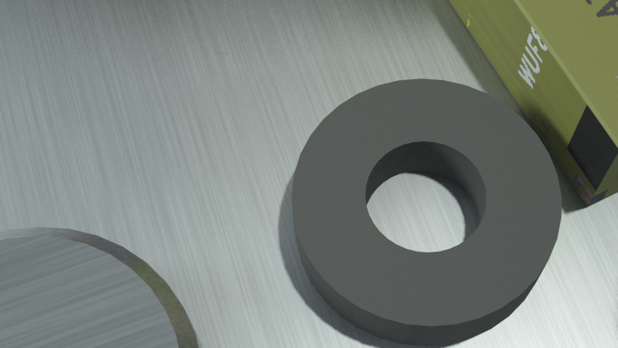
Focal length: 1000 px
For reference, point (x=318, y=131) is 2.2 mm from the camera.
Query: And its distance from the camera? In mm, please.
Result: That 2.2 mm doesn't fit this picture. I'd estimate 273 mm.
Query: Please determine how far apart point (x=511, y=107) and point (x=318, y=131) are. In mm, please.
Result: around 62 mm
